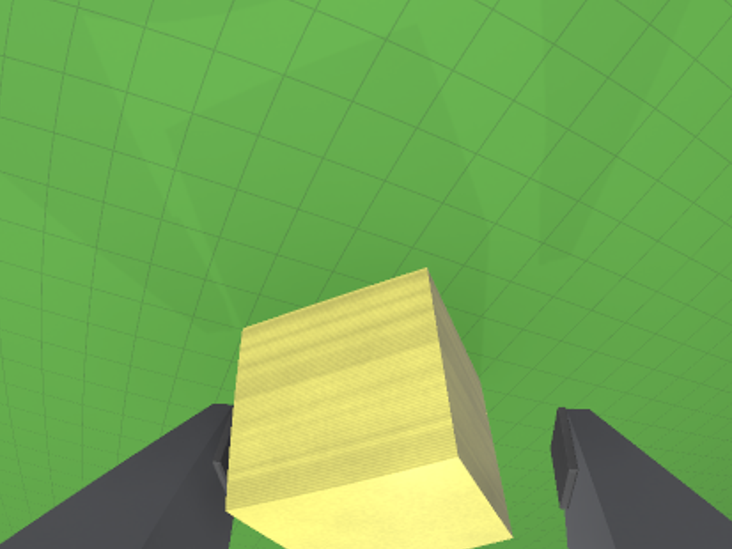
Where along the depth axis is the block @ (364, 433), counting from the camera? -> About 88 mm.
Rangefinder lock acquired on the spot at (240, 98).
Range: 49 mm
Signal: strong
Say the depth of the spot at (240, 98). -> I'll go with the given 49 mm.
